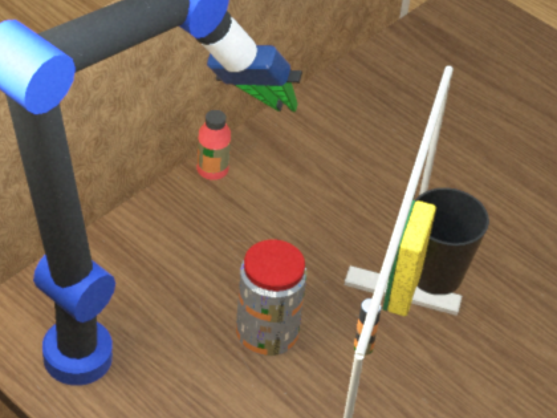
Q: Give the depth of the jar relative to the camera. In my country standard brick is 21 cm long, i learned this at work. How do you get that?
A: Real size ≈ 8.2 cm
Edges: (239, 294), (303, 300)
Size in the image = √((303 - 239)² + (300 - 294)²) = 64 px
Focal length ≈ 1450 px
Distance = focal length × real size / size in the image = 1450 × 8.2 / 64 = 185.8 cm
